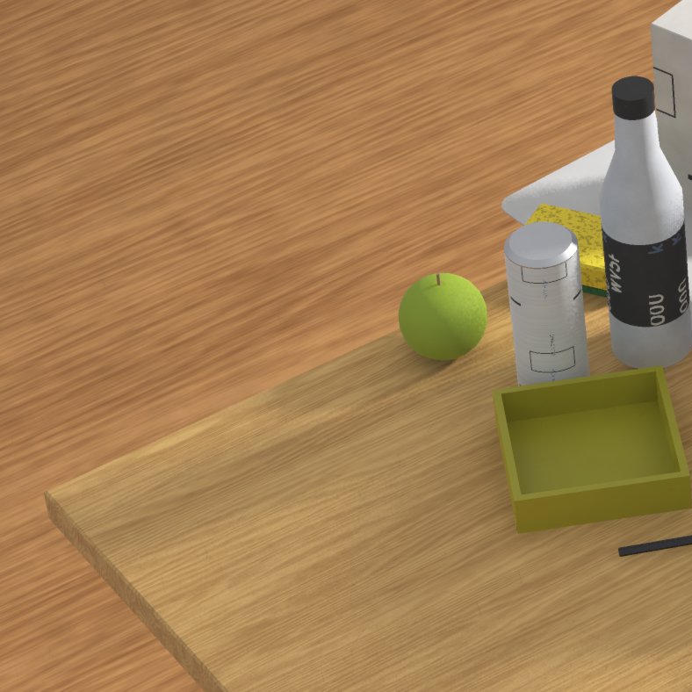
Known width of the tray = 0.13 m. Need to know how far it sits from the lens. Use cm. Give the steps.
Actual span = 13.0 cm (as stated)
Endpoints: (504, 461), (679, 436)
Apparent span = sqrt((679 - 504)**2 + (461 - 436)**2) = 177 px
Focal length ~ 3990 px
Distance = focal length * actual span / apparent span = 3990 * 13.0 / 177 = 293.1 cm
